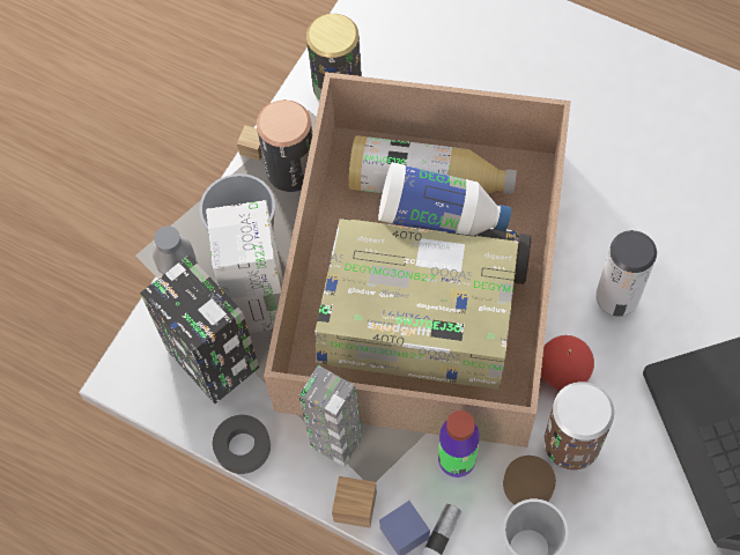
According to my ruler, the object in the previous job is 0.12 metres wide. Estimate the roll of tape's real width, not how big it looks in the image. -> 0.07 metres
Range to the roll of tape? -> 1.53 metres
